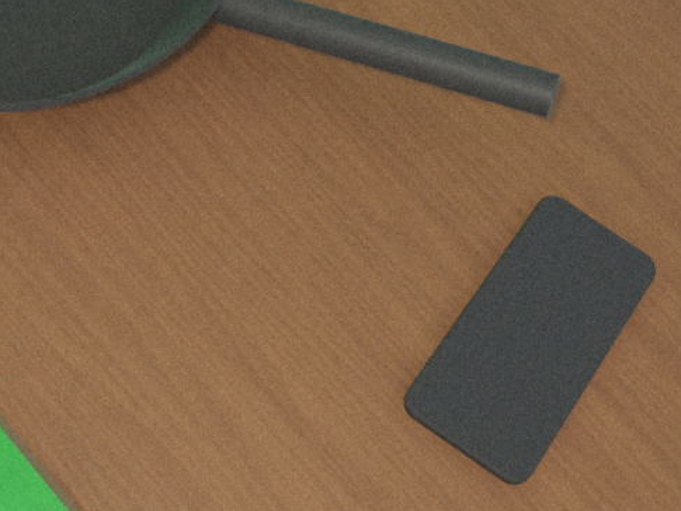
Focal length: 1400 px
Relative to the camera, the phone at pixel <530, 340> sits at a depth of 66.6 centimeters.
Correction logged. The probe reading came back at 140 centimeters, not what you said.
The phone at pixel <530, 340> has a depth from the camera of 140 centimeters.
